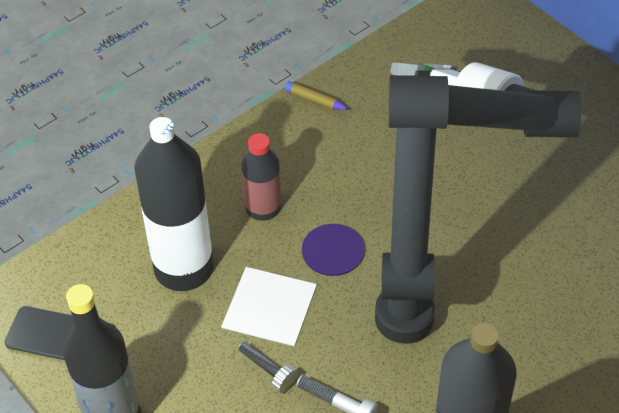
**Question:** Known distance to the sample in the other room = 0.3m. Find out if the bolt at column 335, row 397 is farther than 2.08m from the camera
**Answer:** No

